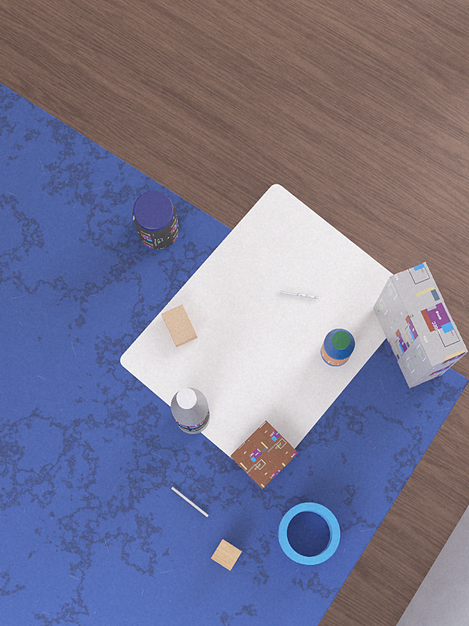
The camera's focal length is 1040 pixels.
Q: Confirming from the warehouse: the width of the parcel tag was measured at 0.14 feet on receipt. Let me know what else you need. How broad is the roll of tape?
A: approximately 0.3 feet
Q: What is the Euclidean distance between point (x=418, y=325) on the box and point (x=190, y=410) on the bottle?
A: approximately 1.2 feet
